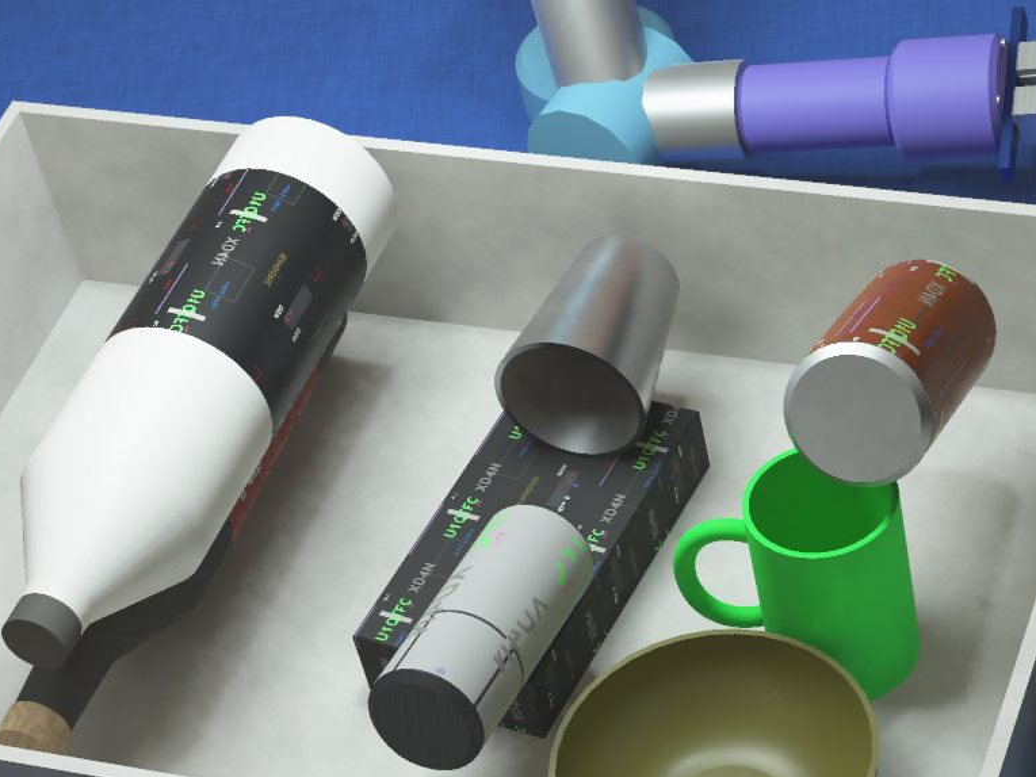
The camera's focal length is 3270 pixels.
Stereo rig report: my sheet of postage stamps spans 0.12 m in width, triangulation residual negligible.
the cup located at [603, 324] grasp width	0.07 m
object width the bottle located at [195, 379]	0.09 m
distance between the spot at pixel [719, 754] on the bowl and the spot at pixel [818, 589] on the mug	0.1 m
